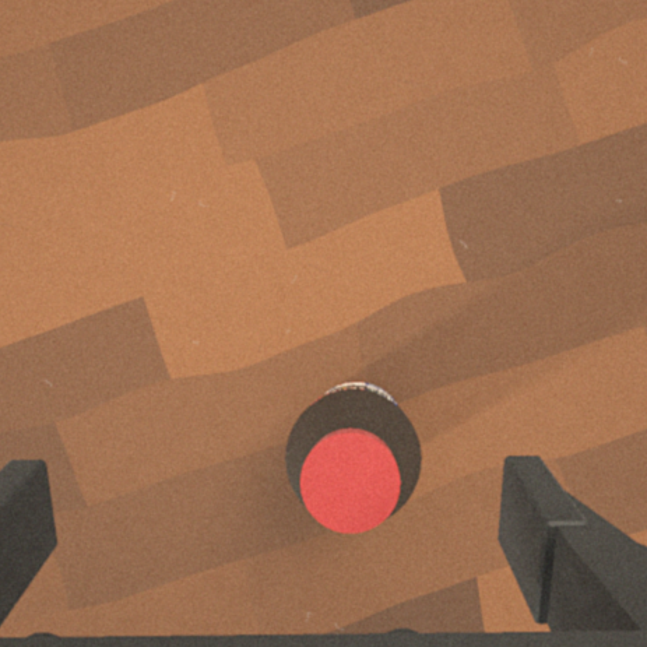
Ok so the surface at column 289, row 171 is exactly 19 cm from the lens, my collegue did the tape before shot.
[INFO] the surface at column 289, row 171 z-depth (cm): 19
